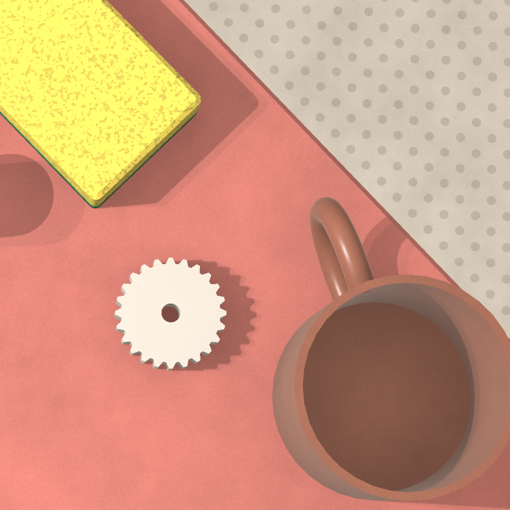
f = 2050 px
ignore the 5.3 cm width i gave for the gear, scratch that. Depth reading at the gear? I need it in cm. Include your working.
Physical span: about 3.8 cm
Endpoints: (120, 308), (219, 319)
Span in pixels = sqrt((219 - 120)^2 + (319 - 308)^2) = 100 px
Depth = focal length * physical span / span in pixels = 2050 * 3.8 / 100 = 77.9 cm
